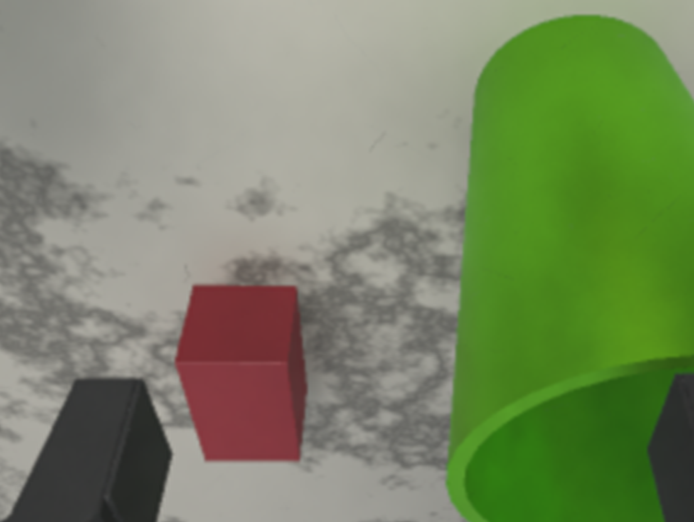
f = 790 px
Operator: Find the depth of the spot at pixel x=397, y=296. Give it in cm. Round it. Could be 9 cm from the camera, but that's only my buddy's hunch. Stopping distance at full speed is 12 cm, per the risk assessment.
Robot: 27 cm
